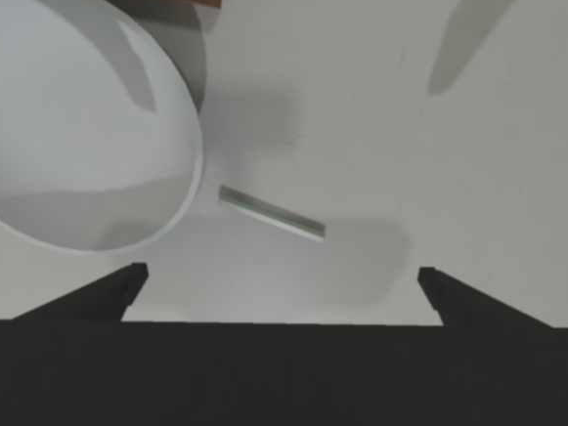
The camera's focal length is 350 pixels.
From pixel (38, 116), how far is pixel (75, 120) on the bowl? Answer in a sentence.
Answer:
Going straight from pixel (75, 120) on the bowl to pixel (38, 116) covers 1.7 cm.
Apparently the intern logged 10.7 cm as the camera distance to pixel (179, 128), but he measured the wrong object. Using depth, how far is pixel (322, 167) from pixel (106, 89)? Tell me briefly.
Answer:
The straight-line distance between pixel (322, 167) and pixel (106, 89) is 10.7 cm.
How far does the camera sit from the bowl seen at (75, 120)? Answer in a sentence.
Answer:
The camera is separated from the bowl seen at (75, 120) by 16.2 cm.
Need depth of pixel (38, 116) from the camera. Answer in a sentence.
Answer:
Seen from the camera, pixel (38, 116) lies at a depth of 16.1 cm.
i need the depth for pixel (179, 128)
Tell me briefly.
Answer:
Pixel (179, 128) has a depth from the camera of 15.7 cm.
